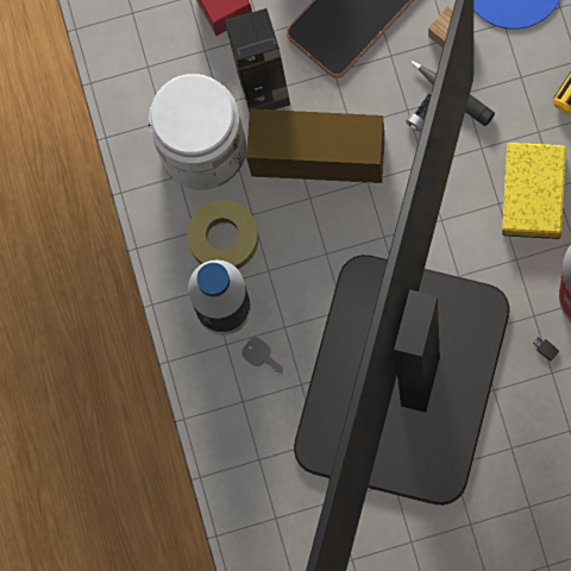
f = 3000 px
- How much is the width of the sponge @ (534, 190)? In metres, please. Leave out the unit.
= 0.06
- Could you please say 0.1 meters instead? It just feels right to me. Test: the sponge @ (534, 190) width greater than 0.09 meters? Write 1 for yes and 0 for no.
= 0
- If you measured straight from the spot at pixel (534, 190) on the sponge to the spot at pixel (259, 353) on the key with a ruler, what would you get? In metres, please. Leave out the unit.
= 0.31
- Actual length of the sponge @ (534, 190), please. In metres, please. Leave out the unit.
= 0.09
